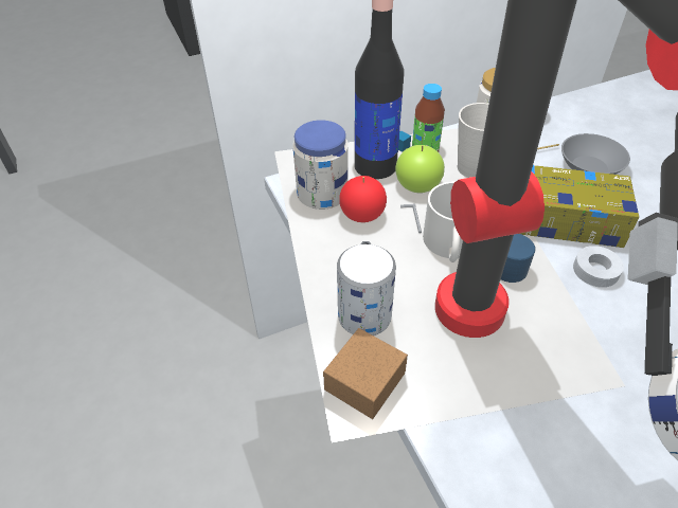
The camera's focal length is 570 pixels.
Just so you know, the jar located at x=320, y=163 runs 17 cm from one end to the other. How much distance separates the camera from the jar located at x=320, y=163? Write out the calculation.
Actual size = 17.0 cm (your figure)
Edge pixels: (320, 120), (320, 209)
Size in the image = 209 - 120 = 89 px
Distance = focal length * actual size / size in the image = 570 * 17.0 / 89 = 108.9 cm
